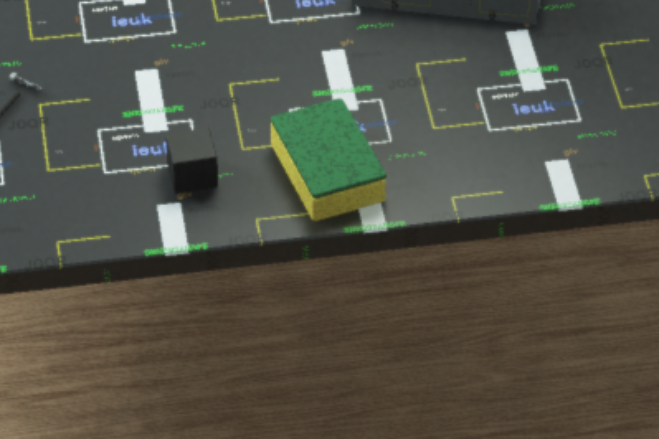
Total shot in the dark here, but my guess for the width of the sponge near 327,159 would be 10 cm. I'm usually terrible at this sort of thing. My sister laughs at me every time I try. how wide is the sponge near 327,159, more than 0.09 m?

No.

